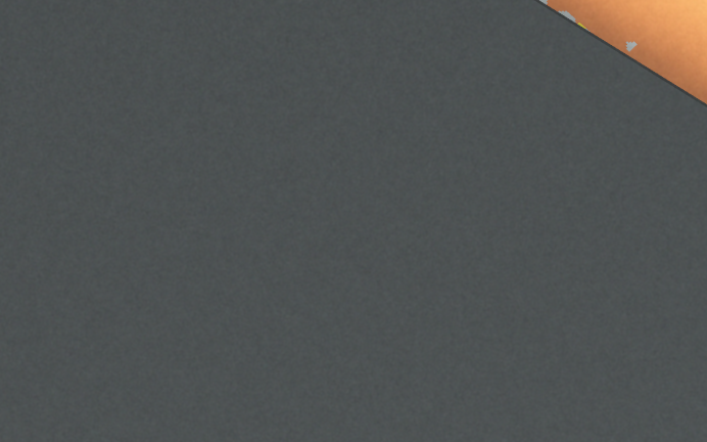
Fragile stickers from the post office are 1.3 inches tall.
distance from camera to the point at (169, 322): 23 inches
